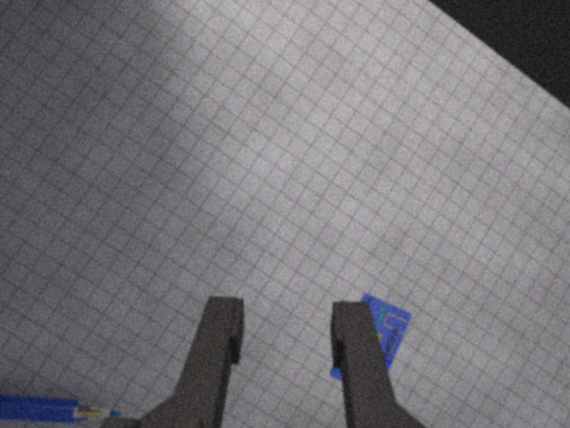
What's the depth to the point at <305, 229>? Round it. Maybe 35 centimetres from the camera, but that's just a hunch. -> 40 centimetres
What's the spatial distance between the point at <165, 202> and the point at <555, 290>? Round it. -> 40 centimetres
